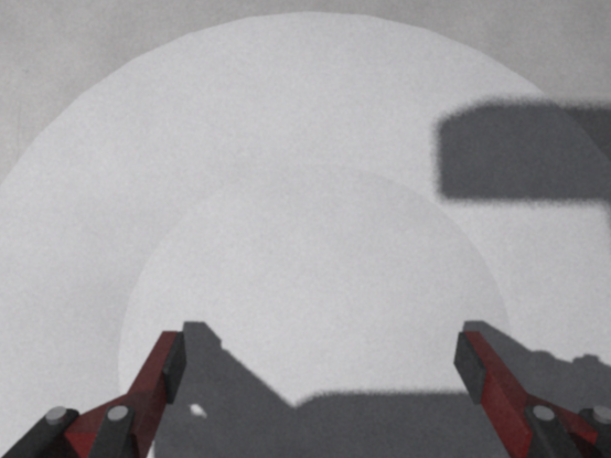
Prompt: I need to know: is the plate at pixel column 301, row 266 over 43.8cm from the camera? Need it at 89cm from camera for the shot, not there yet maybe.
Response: no

